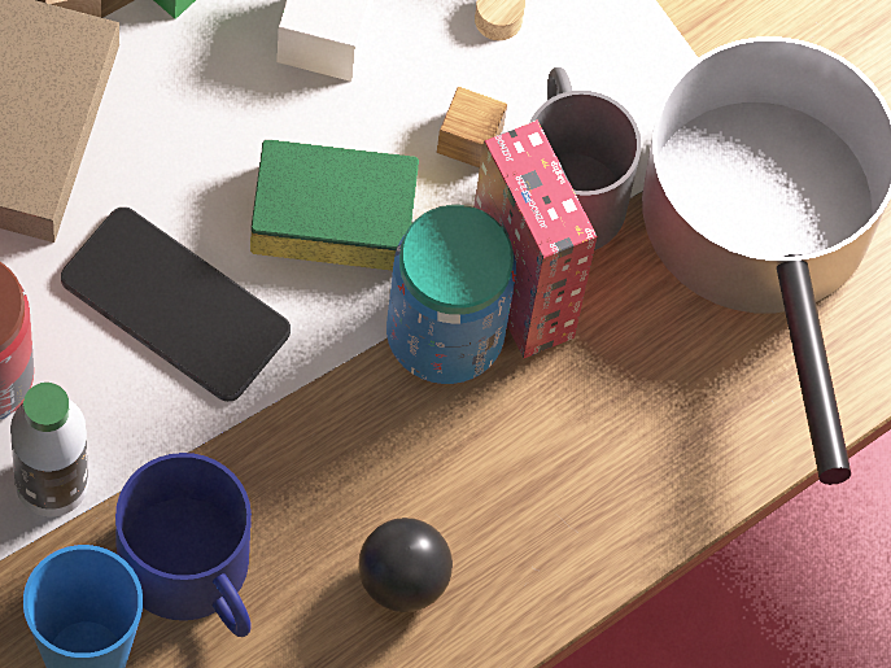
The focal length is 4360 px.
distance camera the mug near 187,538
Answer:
approximately 2.97 m
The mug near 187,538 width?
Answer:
approximately 0.09 m
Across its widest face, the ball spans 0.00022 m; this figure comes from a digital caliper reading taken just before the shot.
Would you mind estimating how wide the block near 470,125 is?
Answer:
approximately 0.04 m
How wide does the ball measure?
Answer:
About 0.06 m, going by the photo. Is 0.00022 m a typo?
